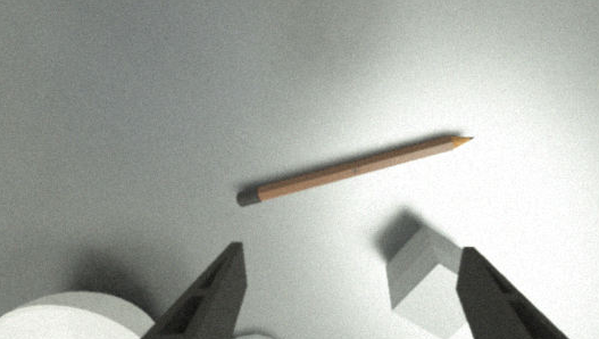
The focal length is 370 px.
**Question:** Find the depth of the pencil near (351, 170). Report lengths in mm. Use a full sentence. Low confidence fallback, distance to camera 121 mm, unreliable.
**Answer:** In camera coordinates, the pencil near (351, 170) has a depth of 178 mm.

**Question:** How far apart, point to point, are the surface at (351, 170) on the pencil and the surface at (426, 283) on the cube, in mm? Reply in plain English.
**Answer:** Straight-line distance, the surface at (351, 170) on the pencil to the surface at (426, 283) on the cube: 65 mm.

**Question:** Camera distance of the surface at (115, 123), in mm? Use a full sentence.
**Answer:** The depth at the surface at (115, 123) is 193 mm.

